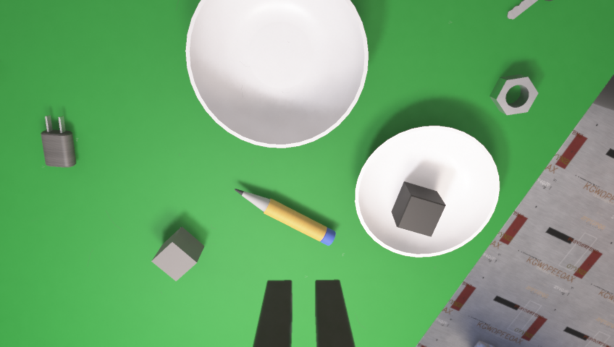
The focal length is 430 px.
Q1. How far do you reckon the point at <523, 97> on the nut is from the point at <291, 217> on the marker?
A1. Straight line: 0.247 m.

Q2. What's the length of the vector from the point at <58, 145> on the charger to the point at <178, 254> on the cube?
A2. About 0.155 m apart.

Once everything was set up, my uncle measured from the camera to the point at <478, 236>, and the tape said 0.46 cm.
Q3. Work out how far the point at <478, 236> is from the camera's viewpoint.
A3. About 0.462 m, going by the photo. Is 0.46 cm a typo?

